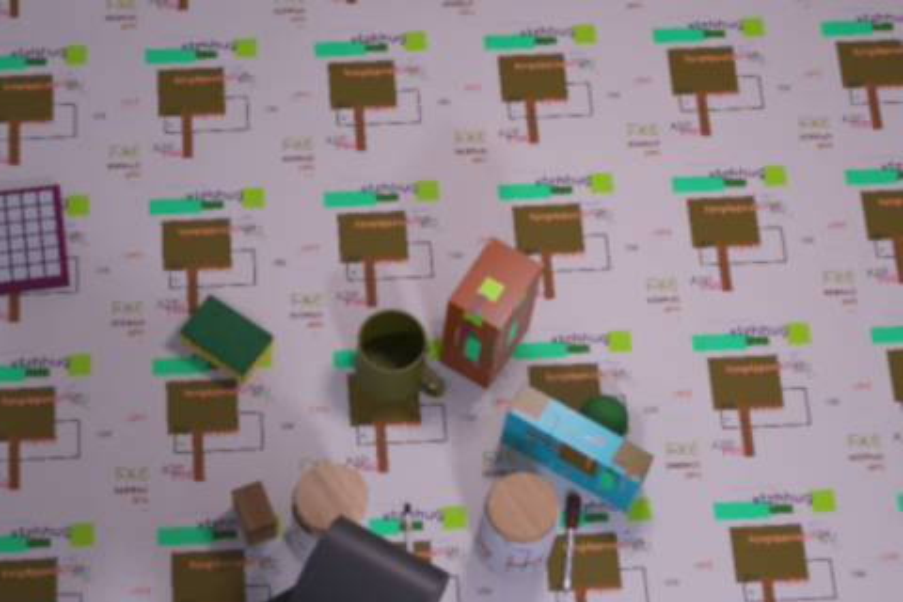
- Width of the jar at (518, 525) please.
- 0.08 meters.
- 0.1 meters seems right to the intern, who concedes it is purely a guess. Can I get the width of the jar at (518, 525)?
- 0.08 meters.
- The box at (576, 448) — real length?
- 0.16 meters.
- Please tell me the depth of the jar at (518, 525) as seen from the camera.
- 2.31 meters.
